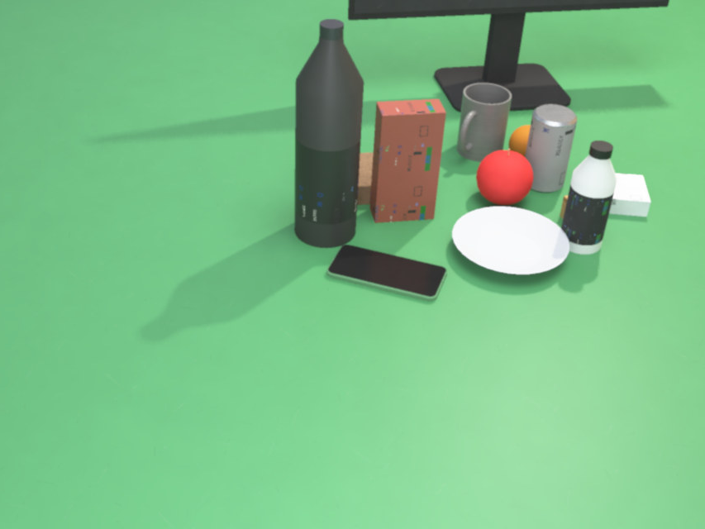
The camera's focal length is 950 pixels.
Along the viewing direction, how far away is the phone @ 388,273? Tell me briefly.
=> Around 50.1 inches.
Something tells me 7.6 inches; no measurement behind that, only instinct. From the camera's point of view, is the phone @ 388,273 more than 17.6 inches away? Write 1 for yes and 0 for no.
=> 1
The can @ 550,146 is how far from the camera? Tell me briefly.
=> Around 55.7 inches.
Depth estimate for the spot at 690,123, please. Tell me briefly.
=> 65.8 inches from the camera.
